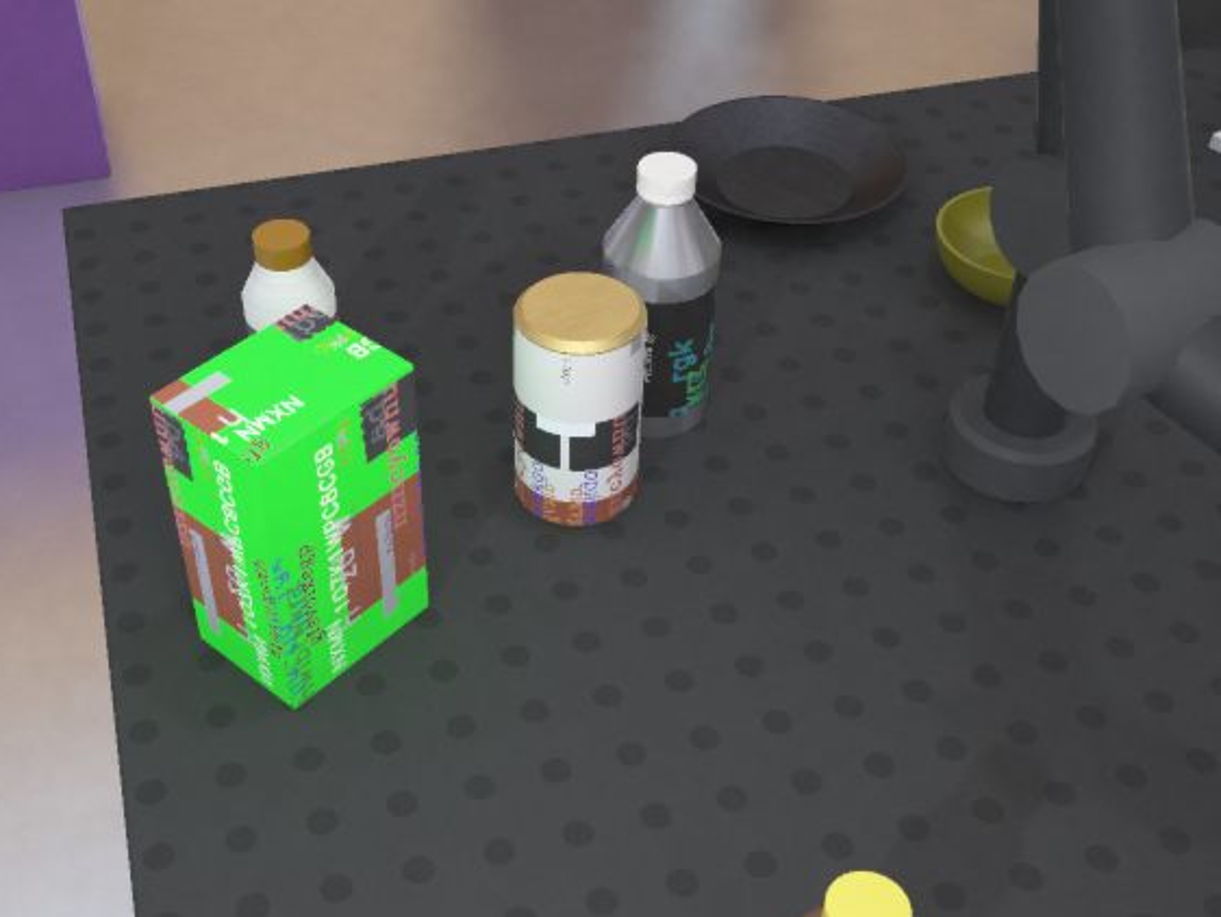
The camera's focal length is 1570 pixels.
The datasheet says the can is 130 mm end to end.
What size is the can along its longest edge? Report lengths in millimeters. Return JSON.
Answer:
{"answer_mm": 130}
